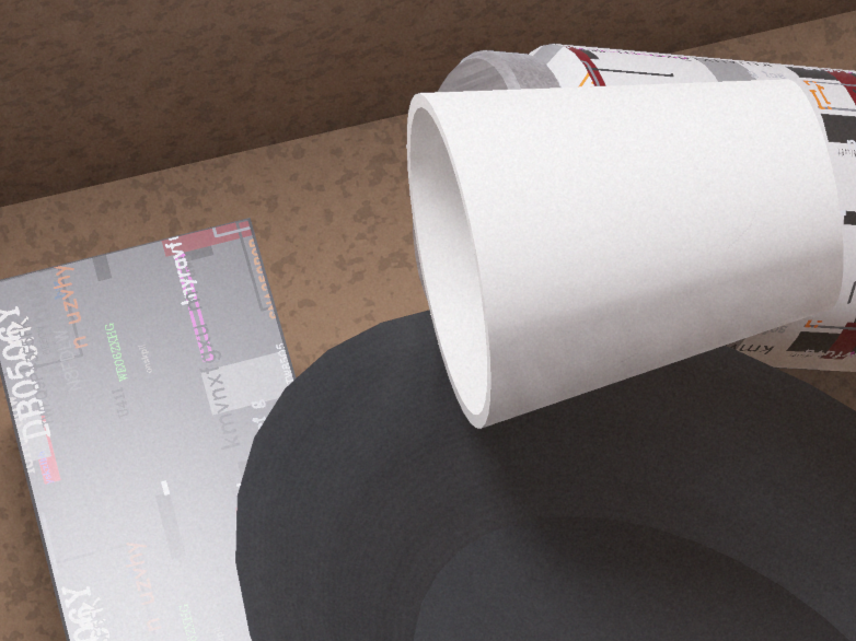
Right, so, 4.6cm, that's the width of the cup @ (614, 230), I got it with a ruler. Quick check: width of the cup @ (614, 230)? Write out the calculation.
True size ≈ 4.6 cm (as stated)
There's nothing to calculate: the width is 4.6 cm.
